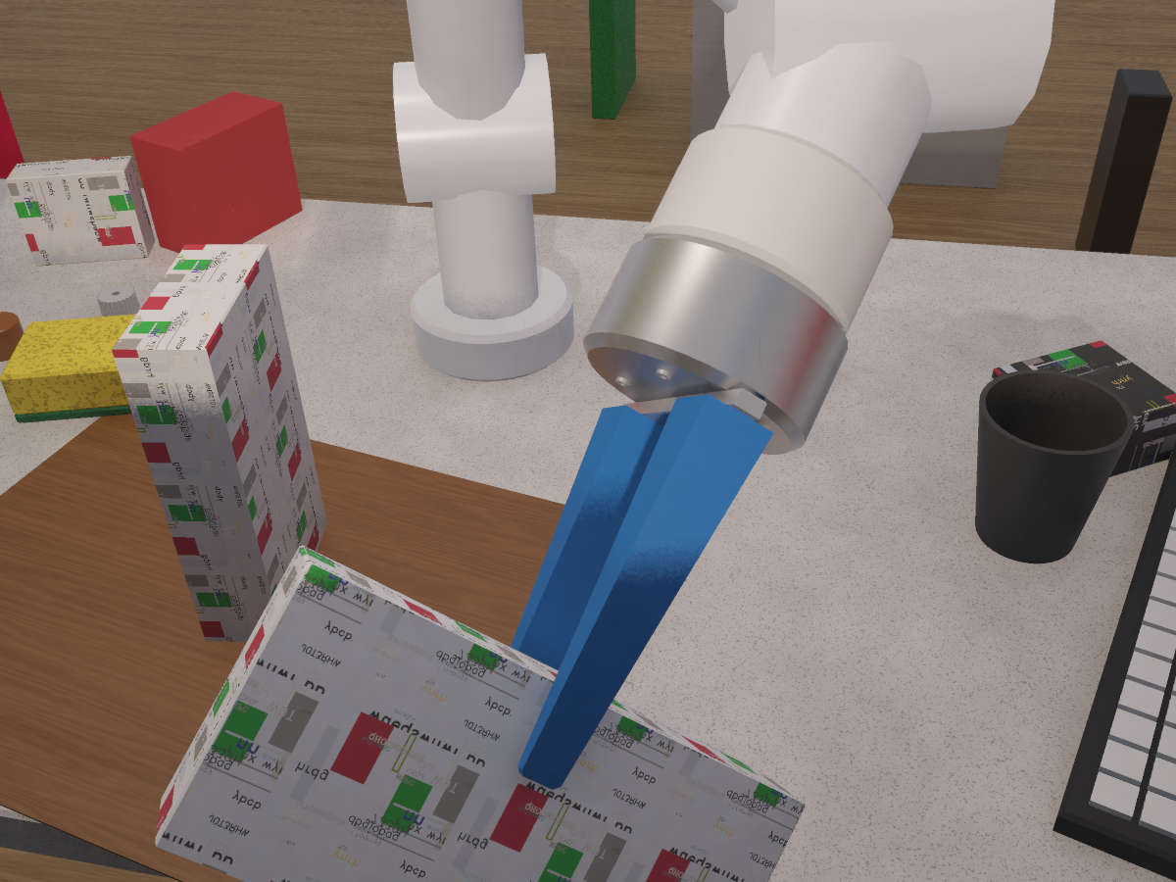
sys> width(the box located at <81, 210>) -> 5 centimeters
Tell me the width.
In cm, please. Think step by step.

True span = 5.0 cm, as given
Answer: 5.0 cm
